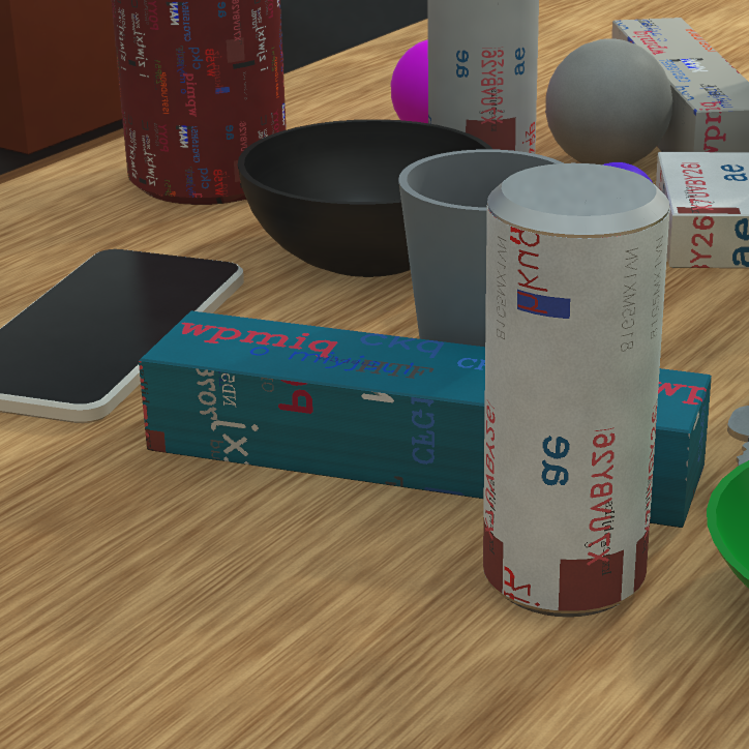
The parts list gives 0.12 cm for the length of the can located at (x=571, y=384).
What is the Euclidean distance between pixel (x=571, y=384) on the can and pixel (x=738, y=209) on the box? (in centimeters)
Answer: 31.9 cm
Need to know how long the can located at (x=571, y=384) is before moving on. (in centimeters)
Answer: Roughly 13.9 cm. The 0.12 cm figure must have the wrong number or unit.
